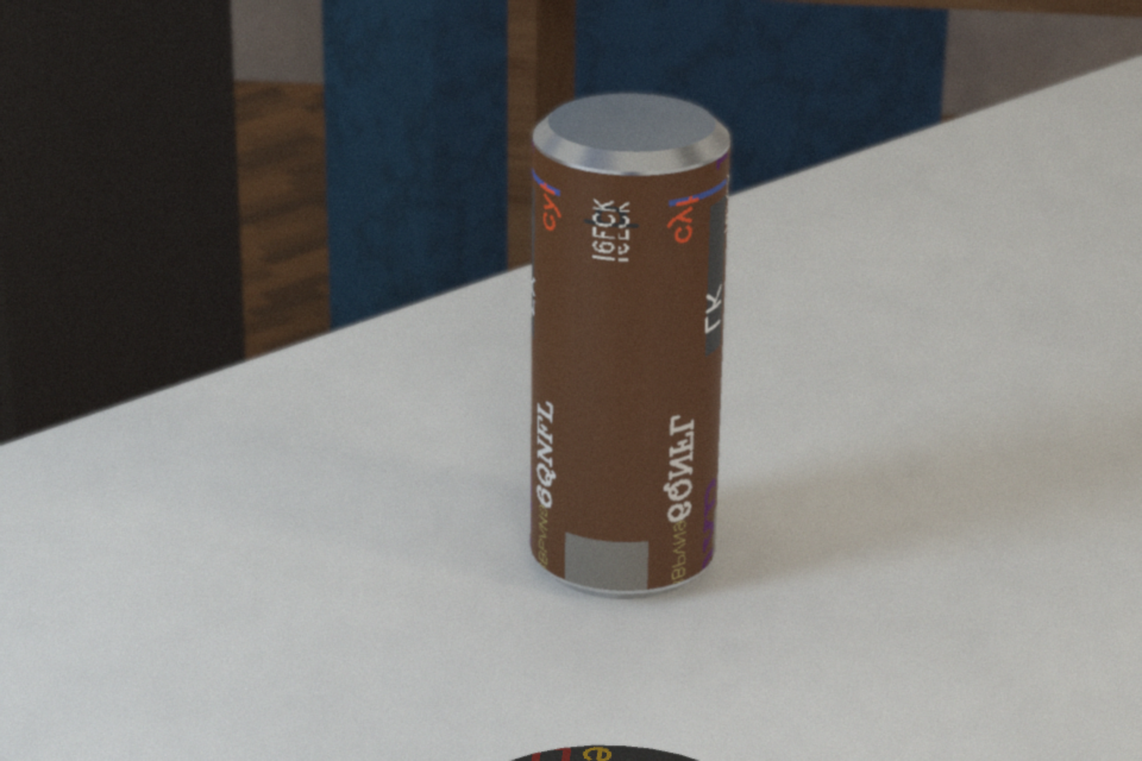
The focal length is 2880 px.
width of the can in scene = 2 inches
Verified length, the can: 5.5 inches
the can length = 5.5 inches
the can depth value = 30.2 inches
